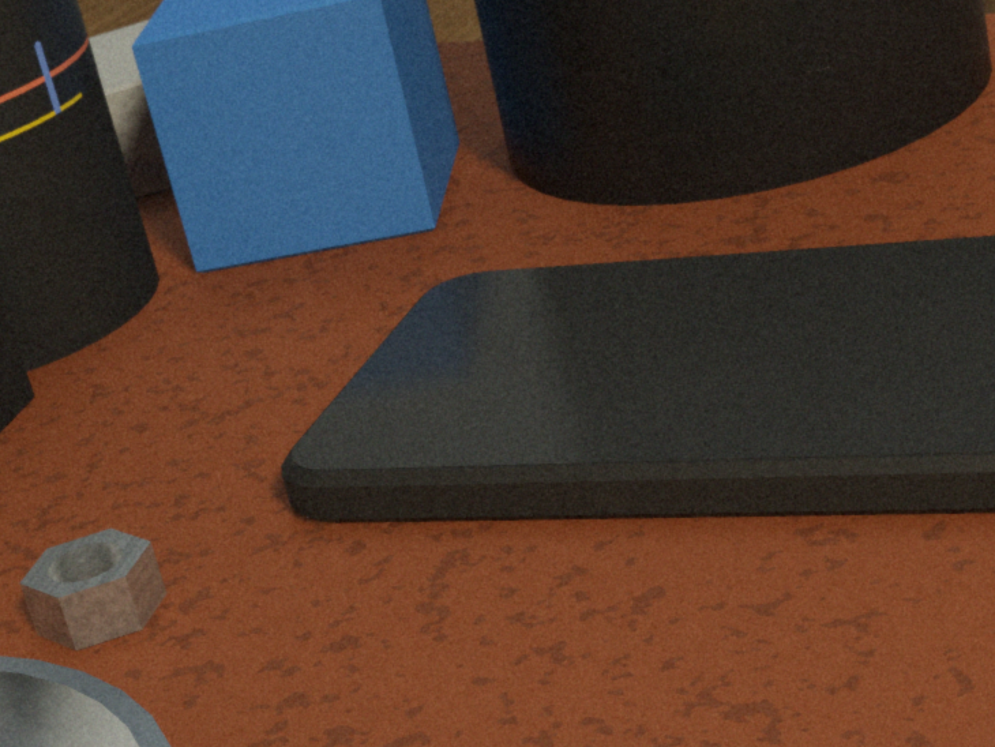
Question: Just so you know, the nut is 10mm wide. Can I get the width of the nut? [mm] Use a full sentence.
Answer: Edge to edge, the nut spans 10mm.

